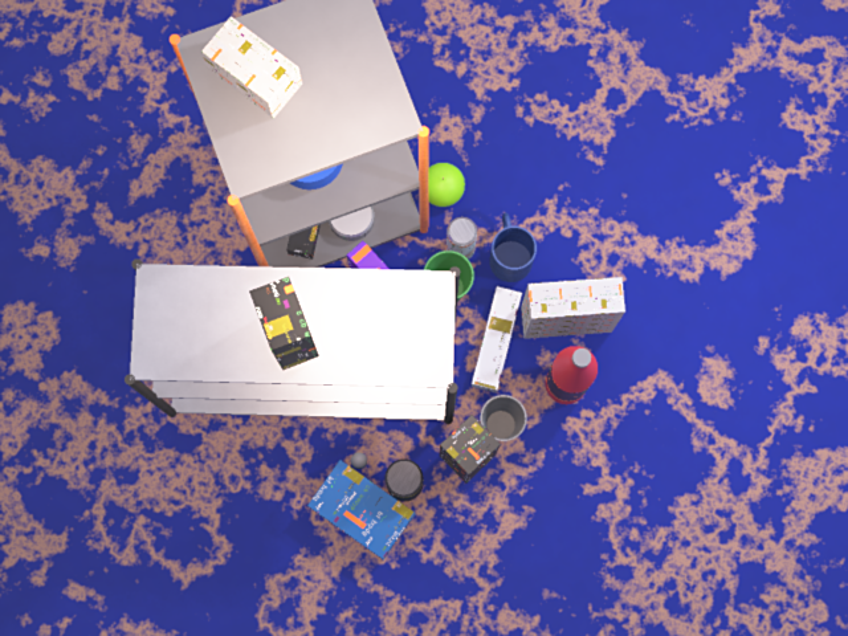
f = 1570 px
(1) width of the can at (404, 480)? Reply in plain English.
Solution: I'd estimate 6 centimetres.
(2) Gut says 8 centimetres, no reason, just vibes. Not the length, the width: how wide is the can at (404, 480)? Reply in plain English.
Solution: Probably around 6 centimetres.
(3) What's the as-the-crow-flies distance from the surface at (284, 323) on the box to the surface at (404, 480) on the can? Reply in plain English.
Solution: It's about 54 centimetres.
